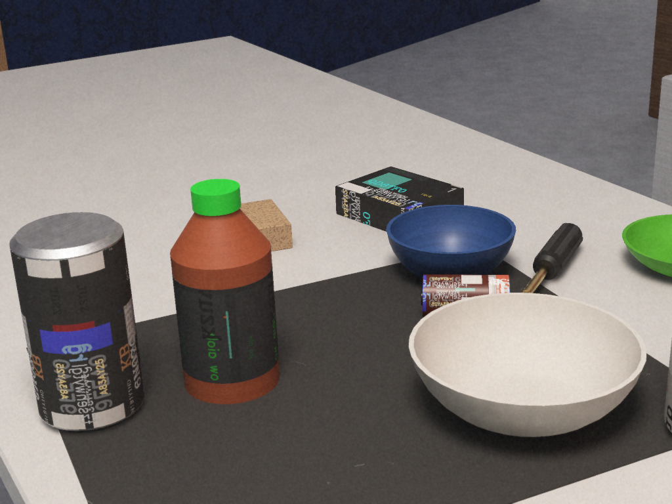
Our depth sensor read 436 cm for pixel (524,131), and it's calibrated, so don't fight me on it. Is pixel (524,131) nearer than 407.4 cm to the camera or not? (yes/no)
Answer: No
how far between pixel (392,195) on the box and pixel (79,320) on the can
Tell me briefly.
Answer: I get 47.7 cm.
